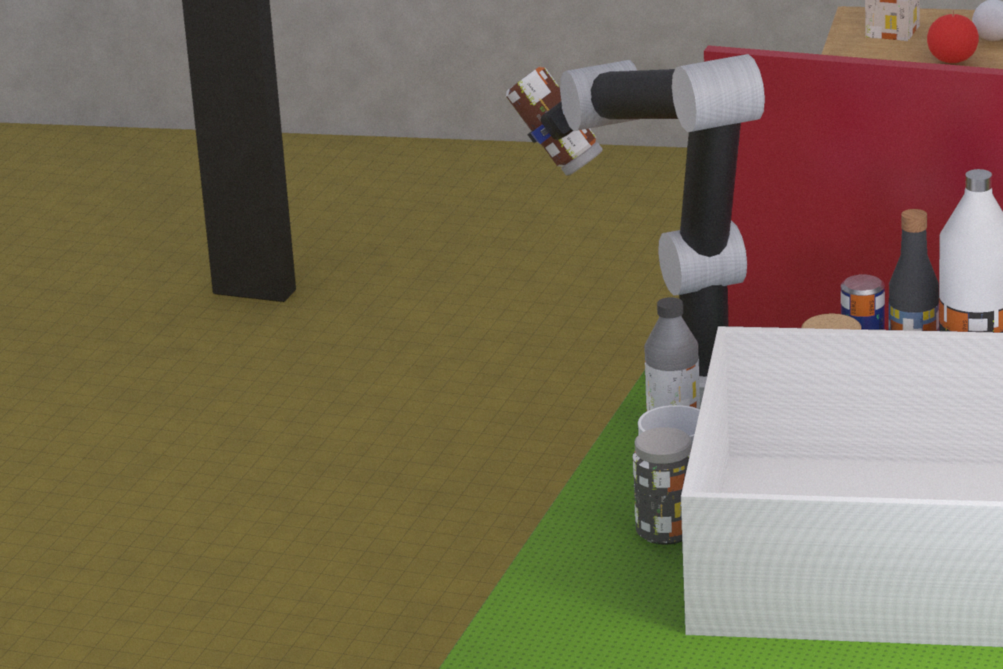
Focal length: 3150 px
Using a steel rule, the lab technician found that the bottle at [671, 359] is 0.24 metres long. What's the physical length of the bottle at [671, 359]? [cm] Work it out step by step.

True span = 24.0 cm (given)
No estimate is needed, so the answer is 24.0 cm.
